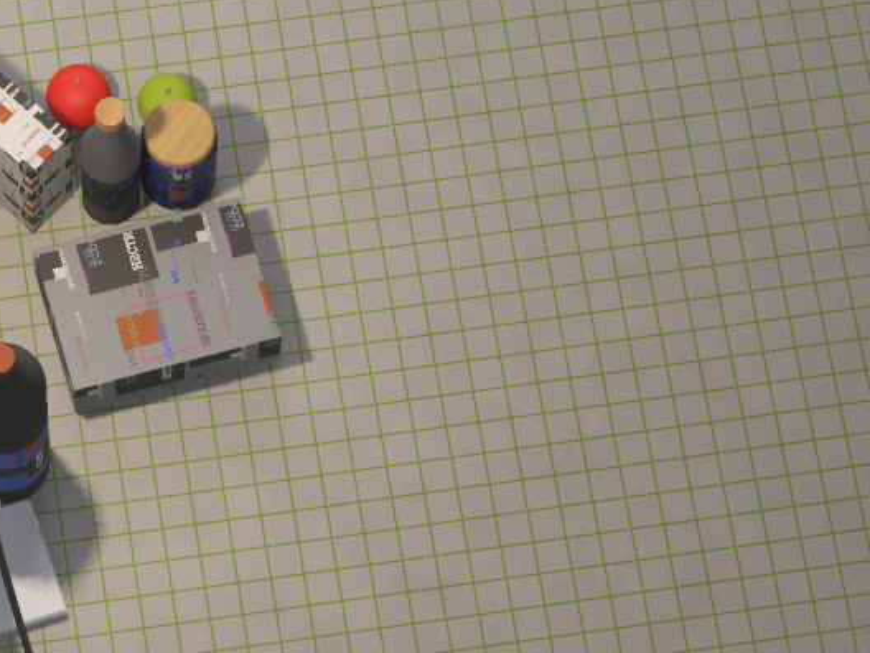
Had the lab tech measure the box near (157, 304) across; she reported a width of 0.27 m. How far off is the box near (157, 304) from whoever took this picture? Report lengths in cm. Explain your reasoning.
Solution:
Real span = 27.0 cm (from the question)
Edges: (53, 331), (262, 276)
Apparent span = √((262 − 53)² + (331 − 276)²) = 216 px
Focal length ≈ 4840 px
Depth = focal length × real span / apparent span = 4840 × 27.0 / 216 = 605.0 cm
